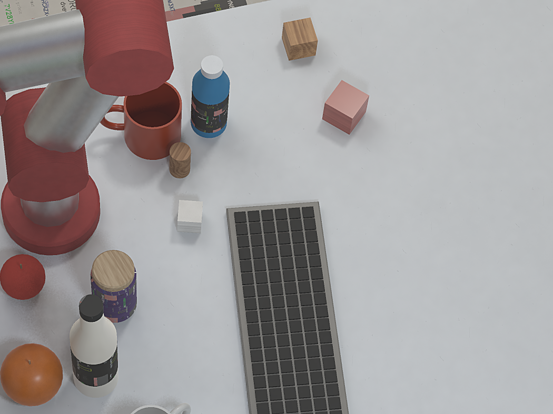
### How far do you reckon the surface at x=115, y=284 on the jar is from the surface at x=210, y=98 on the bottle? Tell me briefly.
Close to 0.31 metres.

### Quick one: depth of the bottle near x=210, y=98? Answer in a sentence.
The bottle near x=210, y=98 sits about 2.52 metres away.

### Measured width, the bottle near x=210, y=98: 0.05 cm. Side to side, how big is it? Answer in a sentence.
Roughly 0.05 metres. The 0.05 cm figure must have the wrong number or unit.

